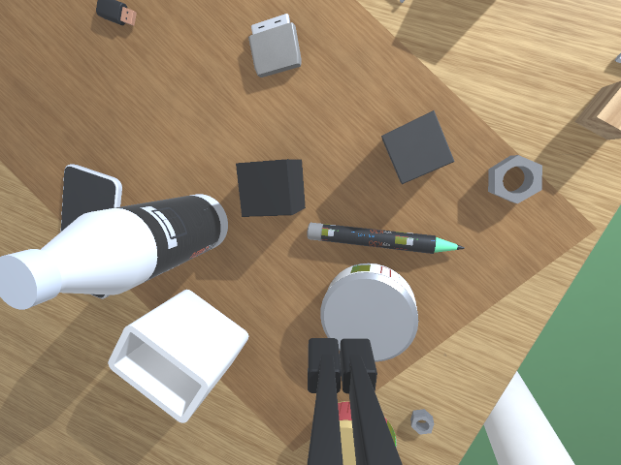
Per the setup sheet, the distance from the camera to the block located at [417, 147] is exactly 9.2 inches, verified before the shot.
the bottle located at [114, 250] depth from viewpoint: 7.8 inches
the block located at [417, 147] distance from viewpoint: 9.2 inches
